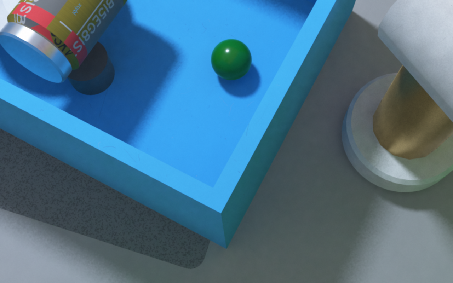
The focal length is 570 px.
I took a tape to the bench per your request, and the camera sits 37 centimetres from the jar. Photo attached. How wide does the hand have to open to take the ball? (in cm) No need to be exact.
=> 3
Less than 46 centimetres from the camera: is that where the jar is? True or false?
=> True.
